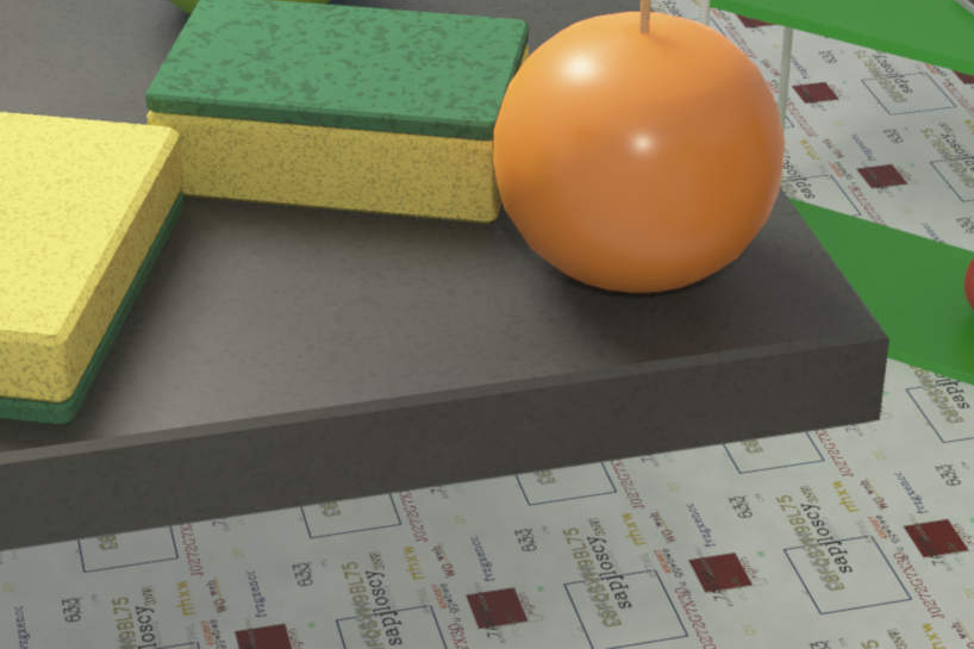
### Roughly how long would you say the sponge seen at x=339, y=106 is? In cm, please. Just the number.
9.8

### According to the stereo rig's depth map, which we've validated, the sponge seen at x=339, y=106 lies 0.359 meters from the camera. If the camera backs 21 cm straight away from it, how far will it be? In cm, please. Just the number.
56.9

